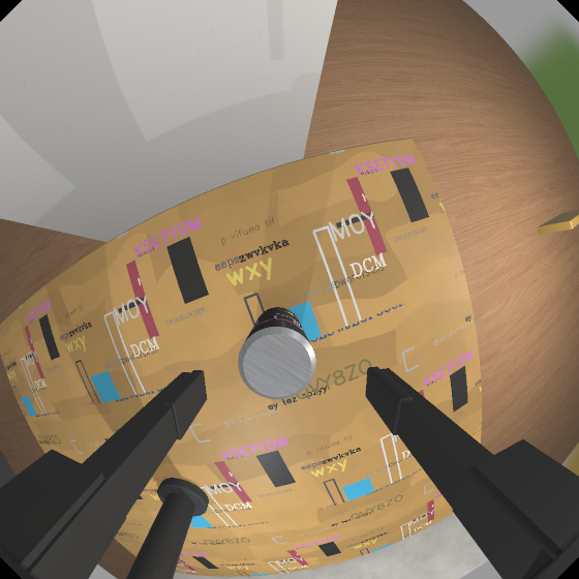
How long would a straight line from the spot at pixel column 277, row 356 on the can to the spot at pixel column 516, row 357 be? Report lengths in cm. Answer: 210.4
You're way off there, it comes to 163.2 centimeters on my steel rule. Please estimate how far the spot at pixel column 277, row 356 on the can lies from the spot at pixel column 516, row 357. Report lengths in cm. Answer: 163.2
